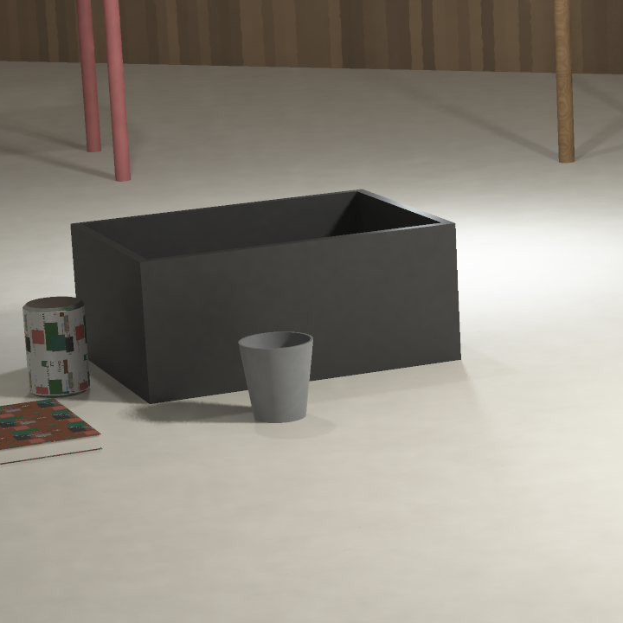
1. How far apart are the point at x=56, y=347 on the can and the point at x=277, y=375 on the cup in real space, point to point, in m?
0.32
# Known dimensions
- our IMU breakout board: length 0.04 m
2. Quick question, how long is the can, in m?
0.12
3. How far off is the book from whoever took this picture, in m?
2.85
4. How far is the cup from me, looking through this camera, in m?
2.87
